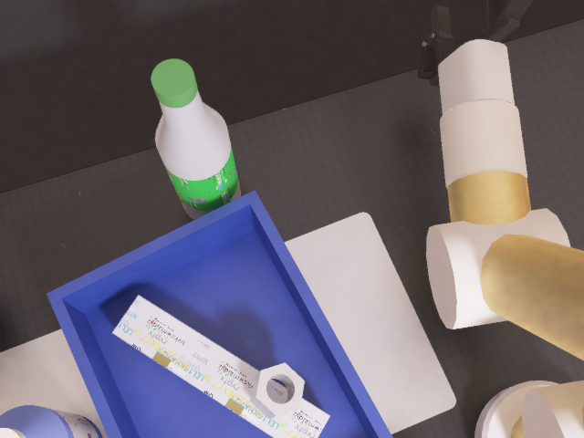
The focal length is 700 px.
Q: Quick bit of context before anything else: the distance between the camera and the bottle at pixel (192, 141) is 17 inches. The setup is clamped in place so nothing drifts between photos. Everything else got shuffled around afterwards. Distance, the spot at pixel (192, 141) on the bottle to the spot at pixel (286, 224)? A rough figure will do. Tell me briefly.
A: 6 inches
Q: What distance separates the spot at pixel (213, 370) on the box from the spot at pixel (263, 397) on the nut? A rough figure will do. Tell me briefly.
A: It comes to 2 inches.
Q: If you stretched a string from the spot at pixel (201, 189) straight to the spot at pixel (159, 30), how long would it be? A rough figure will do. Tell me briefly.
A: Straight line: 17 inches.
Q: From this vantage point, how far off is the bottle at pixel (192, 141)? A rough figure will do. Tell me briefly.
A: You said it's 17 inches.
